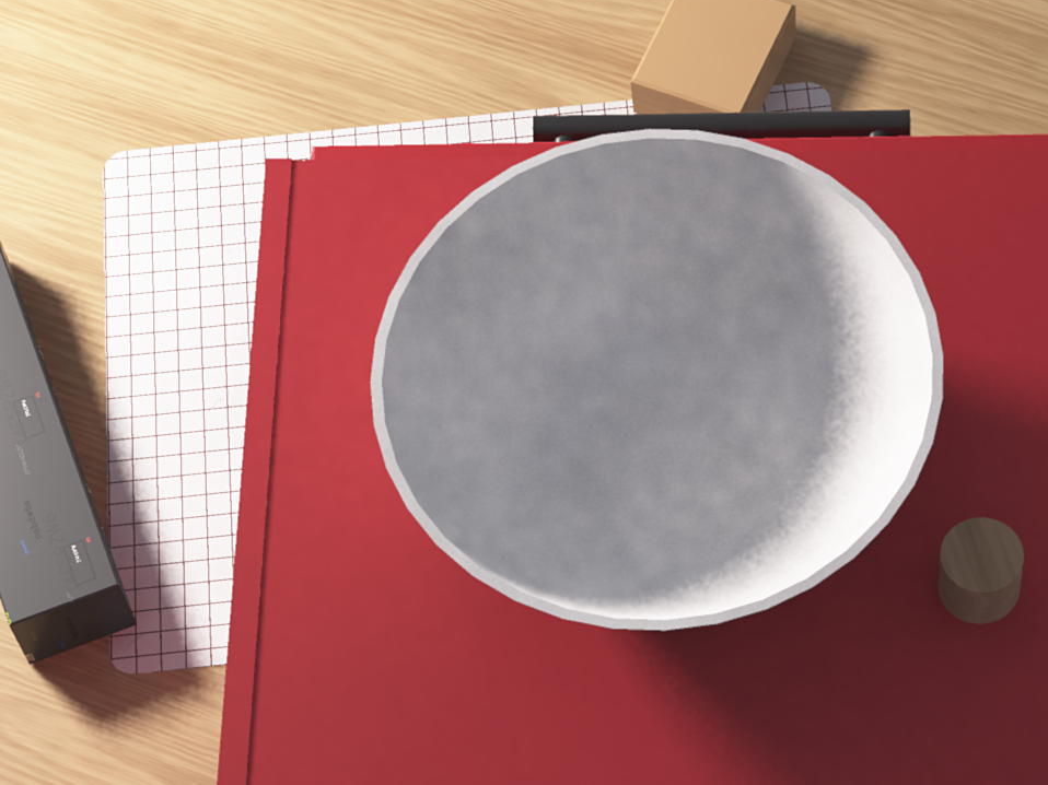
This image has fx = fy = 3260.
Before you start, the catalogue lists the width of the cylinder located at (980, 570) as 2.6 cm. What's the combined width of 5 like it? 13 cm
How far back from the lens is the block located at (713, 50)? 154.4 cm
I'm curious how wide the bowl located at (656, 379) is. 18.2 cm
